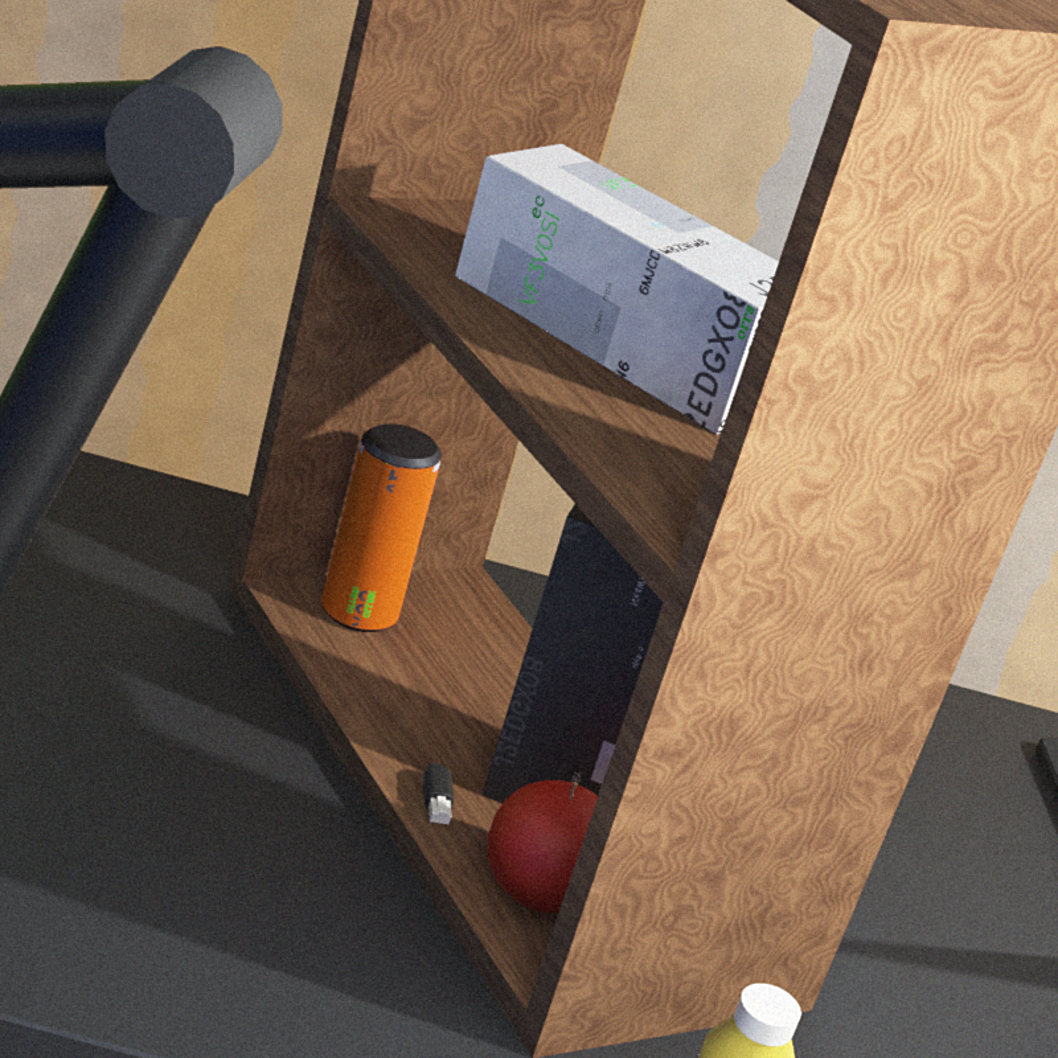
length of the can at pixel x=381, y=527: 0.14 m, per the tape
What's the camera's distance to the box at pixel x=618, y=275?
1.23 m from the camera.
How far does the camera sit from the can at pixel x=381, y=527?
1.45 m.
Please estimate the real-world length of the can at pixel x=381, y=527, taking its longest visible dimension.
It's 0.14 m, as stated.
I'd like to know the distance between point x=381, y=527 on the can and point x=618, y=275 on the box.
0.29 m
